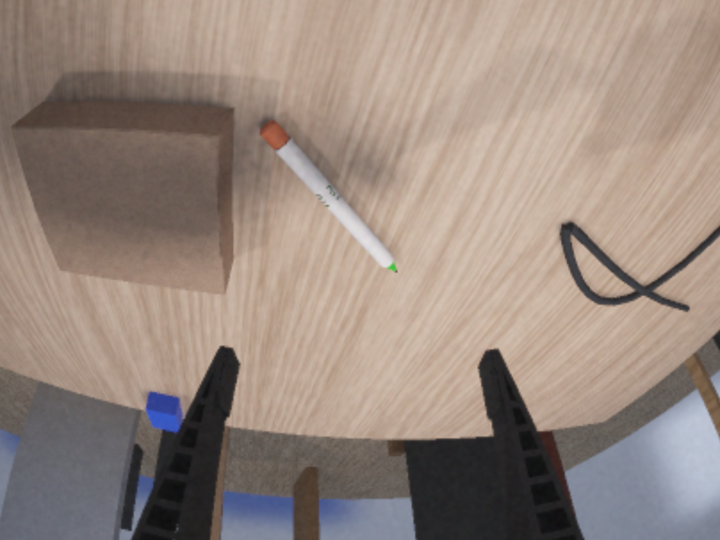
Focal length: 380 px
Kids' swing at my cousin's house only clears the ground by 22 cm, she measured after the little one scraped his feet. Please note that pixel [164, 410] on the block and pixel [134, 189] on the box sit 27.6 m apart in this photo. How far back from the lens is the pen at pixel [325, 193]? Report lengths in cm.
17.5 cm, roughly.
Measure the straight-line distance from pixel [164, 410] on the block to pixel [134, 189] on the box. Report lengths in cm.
It looks closer to 27.6 cm, so I'd double-check that 27.6 m.
